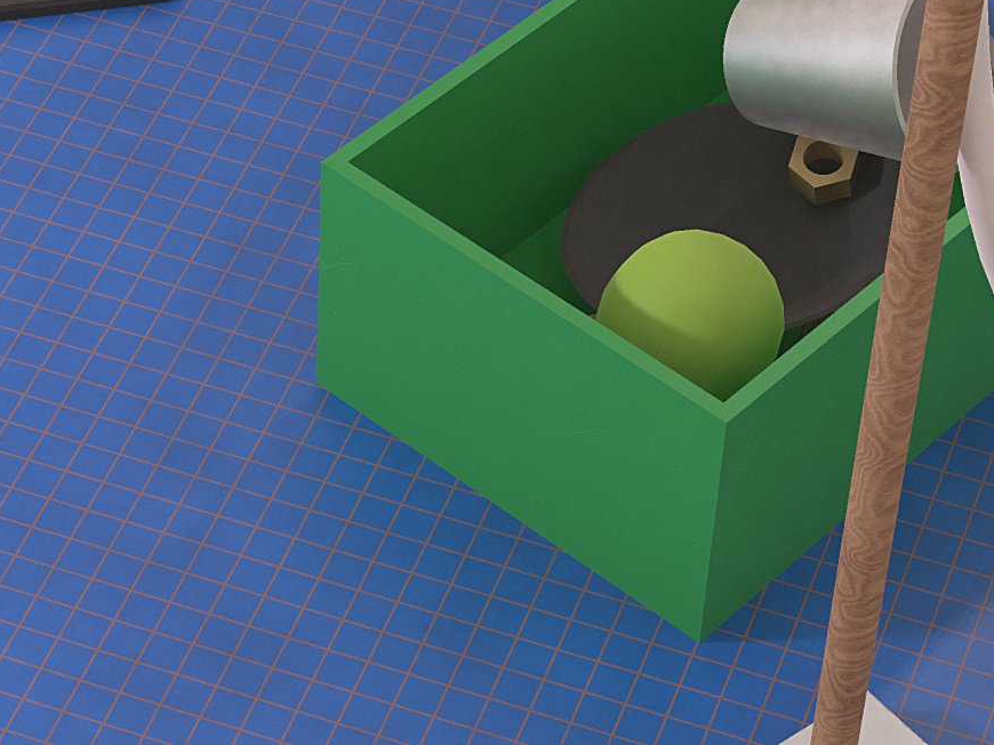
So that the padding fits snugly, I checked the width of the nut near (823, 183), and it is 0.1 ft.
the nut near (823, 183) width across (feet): 0.1
